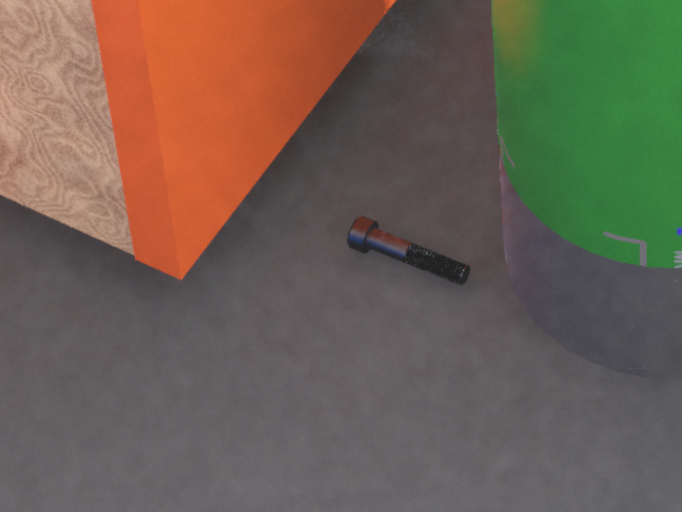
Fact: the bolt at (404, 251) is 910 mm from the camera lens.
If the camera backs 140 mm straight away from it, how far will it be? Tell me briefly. That comes to 1050 mm.
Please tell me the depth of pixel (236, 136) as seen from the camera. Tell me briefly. That's 892 mm.
